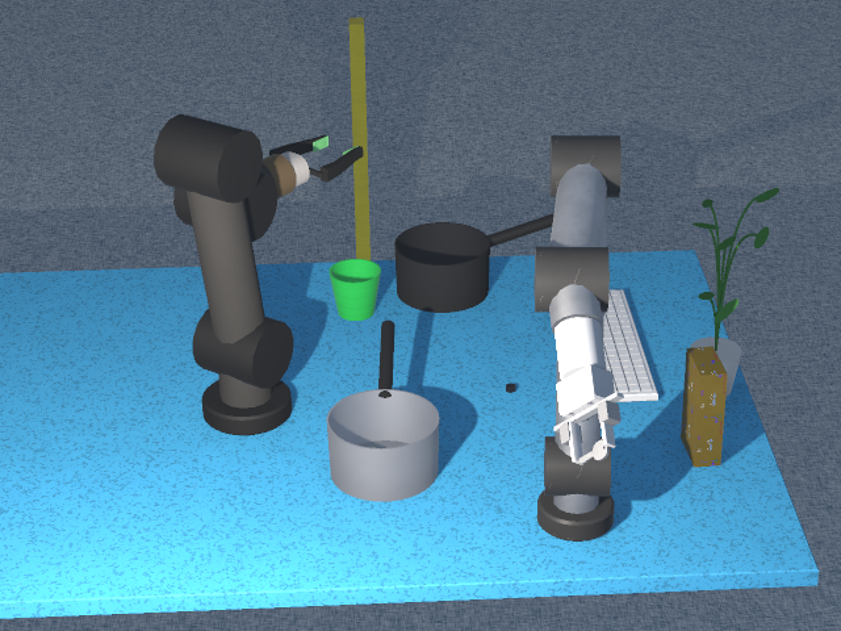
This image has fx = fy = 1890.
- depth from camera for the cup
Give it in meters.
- 3.27m
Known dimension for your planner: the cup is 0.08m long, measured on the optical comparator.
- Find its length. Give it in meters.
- 0.08m
